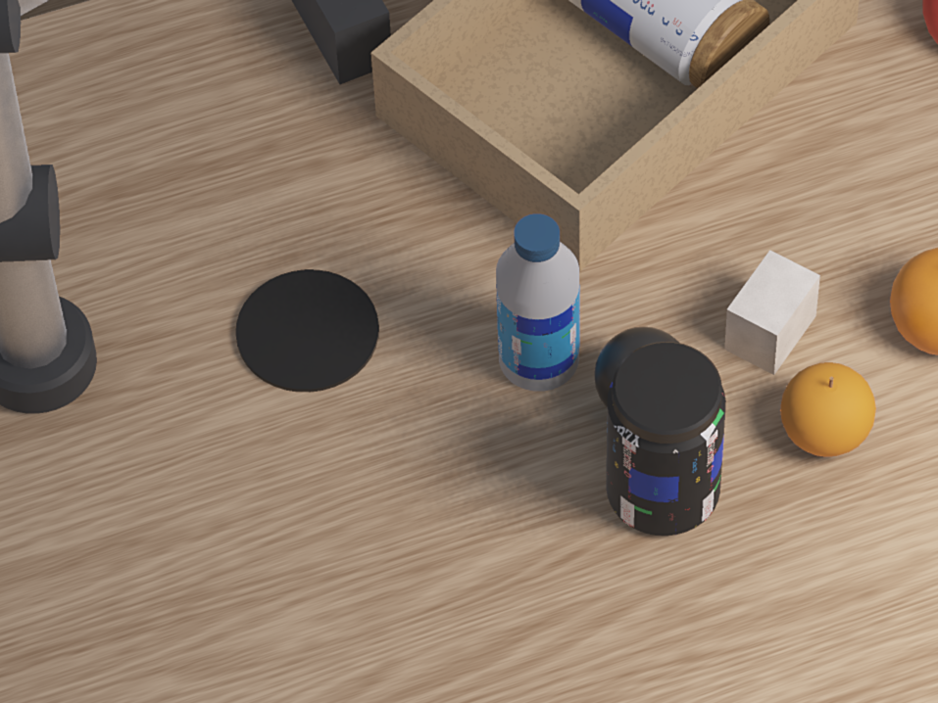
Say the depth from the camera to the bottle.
2.39 metres
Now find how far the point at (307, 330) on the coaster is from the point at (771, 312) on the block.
0.32 metres
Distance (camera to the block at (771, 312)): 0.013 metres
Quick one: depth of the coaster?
2.5 metres
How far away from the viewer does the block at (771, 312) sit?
0.013 metres can't be right. It looks like about 2.45 metres.
